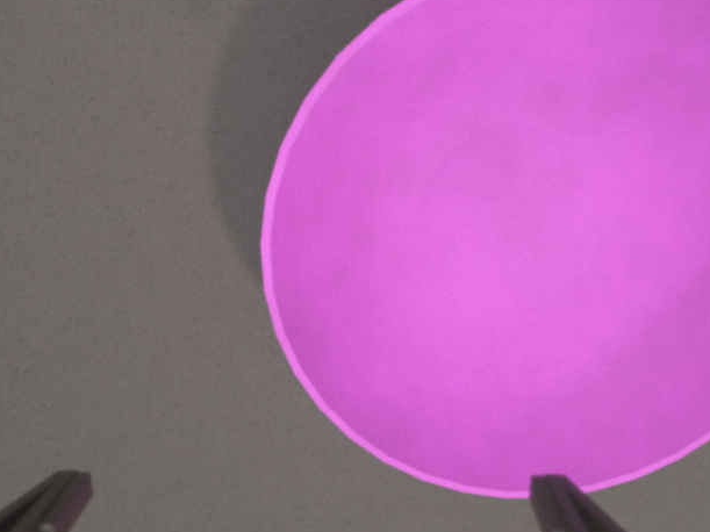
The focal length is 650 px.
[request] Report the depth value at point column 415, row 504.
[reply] 13 inches
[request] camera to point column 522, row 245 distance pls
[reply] 11 inches
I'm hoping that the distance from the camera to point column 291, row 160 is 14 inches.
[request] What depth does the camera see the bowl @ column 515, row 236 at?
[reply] 11 inches
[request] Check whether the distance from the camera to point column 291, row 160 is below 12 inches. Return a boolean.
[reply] true
